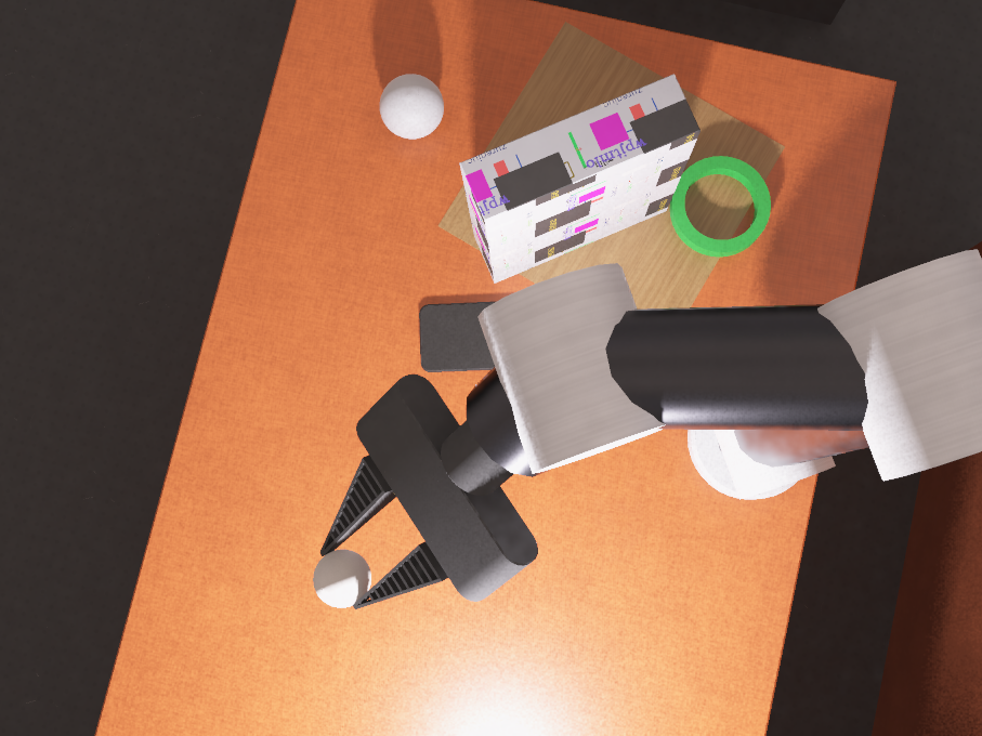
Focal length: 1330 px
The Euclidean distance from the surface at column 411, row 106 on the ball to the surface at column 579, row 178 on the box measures 308 millimeters.
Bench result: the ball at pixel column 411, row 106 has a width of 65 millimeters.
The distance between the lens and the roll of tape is 1391 millimeters.
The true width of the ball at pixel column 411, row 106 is 65 millimeters.
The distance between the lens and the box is 1111 millimeters.
